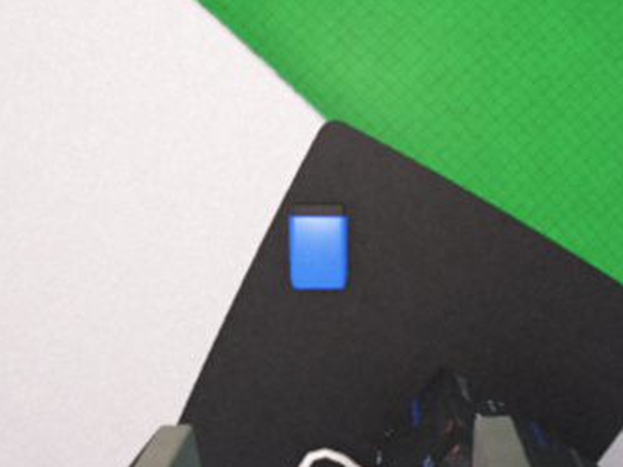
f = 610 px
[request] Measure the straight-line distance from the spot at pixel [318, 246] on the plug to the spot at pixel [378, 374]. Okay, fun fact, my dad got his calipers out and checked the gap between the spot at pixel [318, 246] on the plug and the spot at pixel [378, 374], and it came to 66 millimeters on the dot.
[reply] 66 millimeters
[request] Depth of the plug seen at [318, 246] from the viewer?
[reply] 254 millimeters
